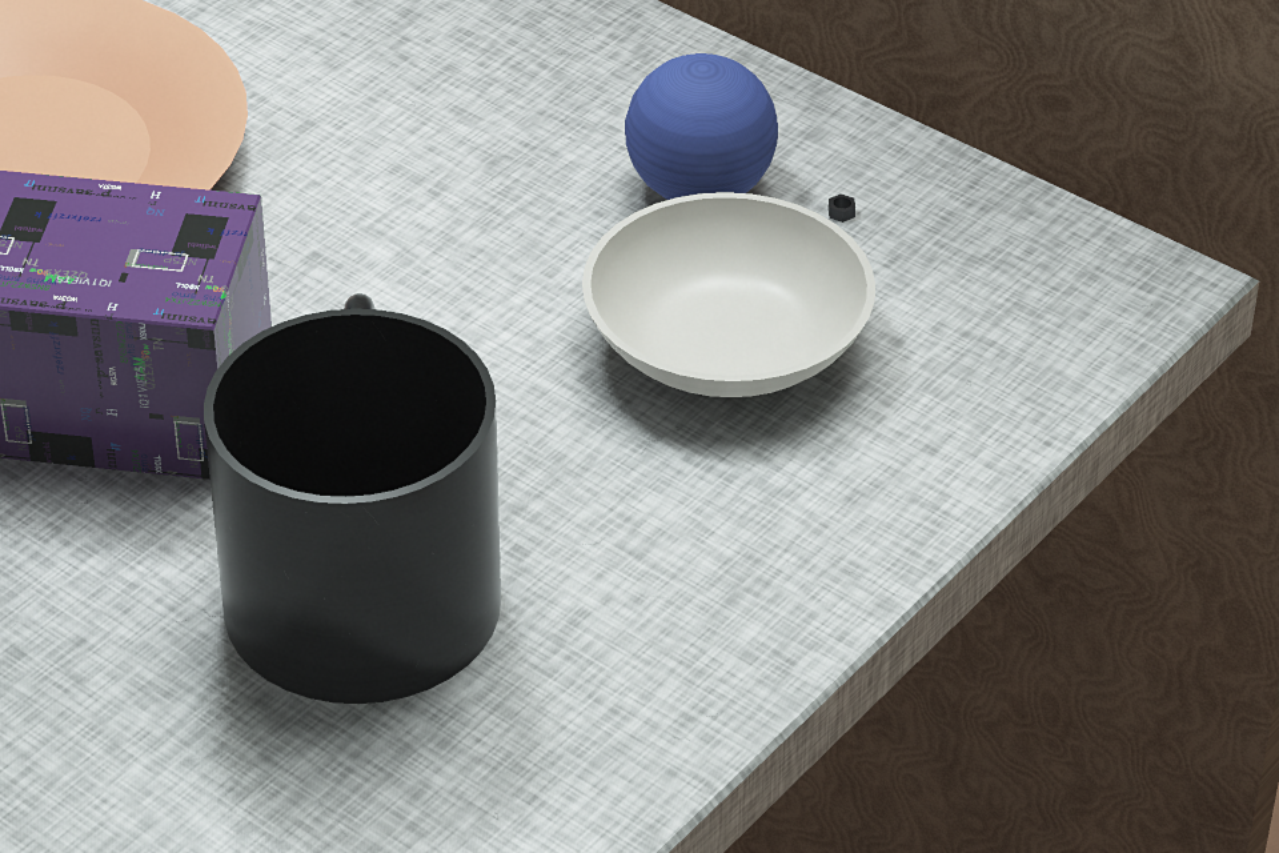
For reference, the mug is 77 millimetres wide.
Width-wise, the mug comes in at 77 millimetres.
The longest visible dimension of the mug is 109 millimetres.
